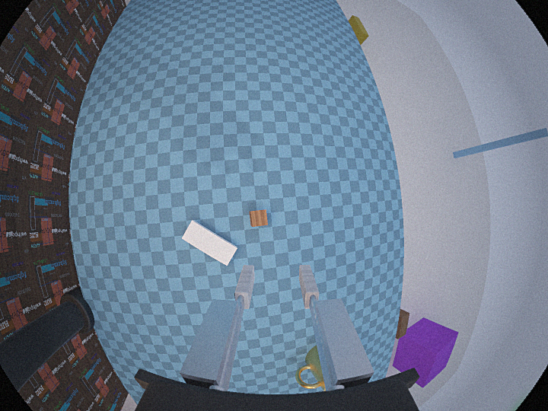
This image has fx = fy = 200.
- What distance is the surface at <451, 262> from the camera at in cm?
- About 163.9 centimetres
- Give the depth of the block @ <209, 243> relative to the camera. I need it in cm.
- About 27.7 centimetres
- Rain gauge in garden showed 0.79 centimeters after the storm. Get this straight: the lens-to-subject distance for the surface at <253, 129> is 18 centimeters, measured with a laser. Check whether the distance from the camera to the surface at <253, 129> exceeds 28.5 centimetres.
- No
